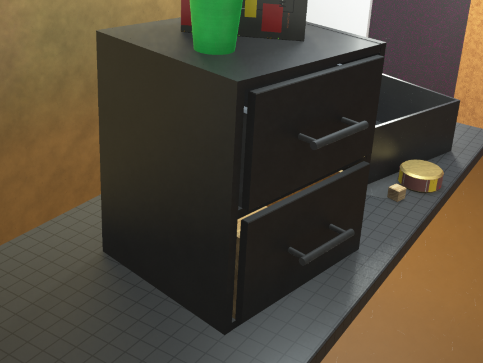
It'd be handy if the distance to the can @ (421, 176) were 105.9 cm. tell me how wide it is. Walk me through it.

Depth ≈ 127.3 cm
Opposite edges: (398, 173), (442, 179)
Apparent size = √((442 − 398)² + (179 − 173)²) = 44 px
Focal length ≈ 660 px
Actual size = depth × apparent size ÷ focal length = 127.3 × 44 ÷ 660 = 8.5 cm
